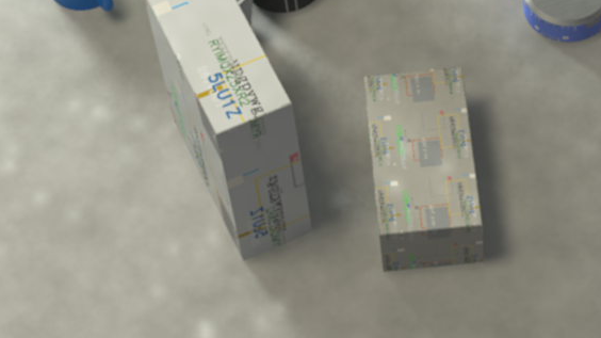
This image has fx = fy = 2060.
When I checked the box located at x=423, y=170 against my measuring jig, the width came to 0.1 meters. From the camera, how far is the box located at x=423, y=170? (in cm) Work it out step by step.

Actual size = 10.0 cm (given)
Edge pixels: (373, 174), (474, 164)
Size in the image = sqrt((474 - 373)^2 + (174 - 164)^2) = 101 px
Distance from the camera = focal length * actual size / size in the image = 2060 * 10.0 / 101 = 204.0 cm
